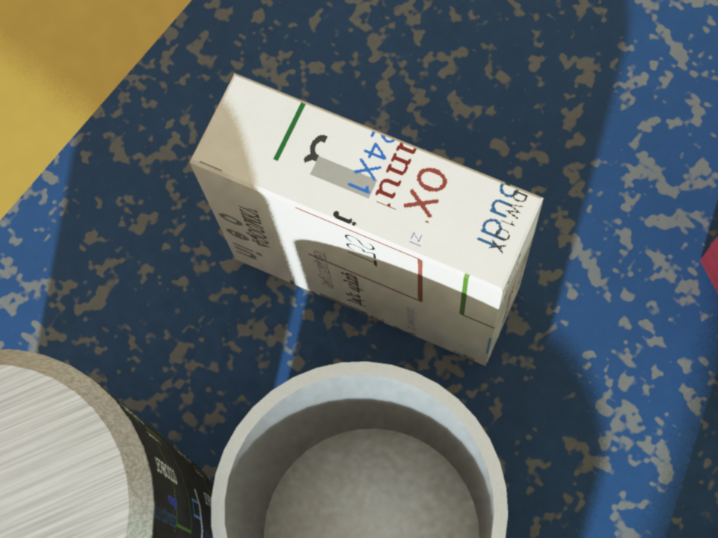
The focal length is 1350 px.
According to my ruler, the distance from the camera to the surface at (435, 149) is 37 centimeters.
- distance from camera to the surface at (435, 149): 37 centimeters
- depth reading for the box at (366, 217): 29 centimeters
